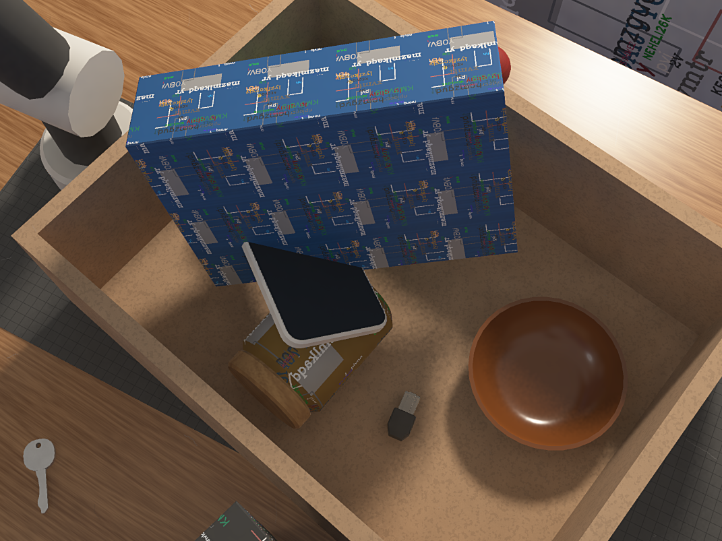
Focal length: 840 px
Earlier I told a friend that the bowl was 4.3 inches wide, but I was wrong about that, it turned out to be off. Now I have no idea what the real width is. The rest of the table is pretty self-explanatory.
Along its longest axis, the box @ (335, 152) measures 8.3 inches.
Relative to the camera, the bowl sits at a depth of 24.4 inches.
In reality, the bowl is 4.4 inches wide.
